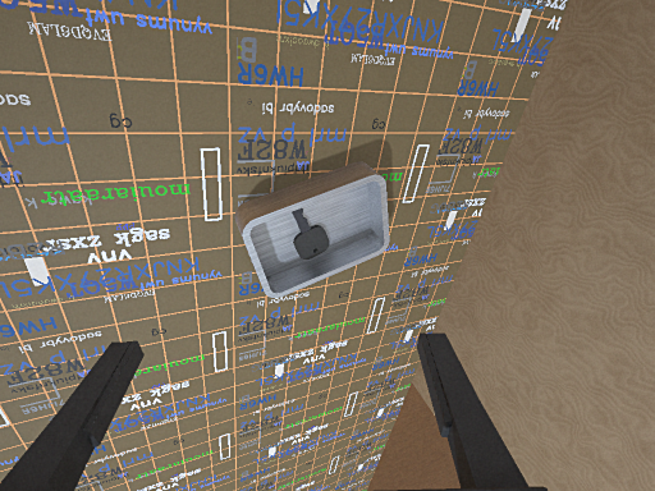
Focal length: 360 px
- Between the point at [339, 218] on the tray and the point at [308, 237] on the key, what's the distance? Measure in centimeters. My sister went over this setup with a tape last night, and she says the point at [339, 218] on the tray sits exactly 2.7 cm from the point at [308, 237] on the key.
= 2.7
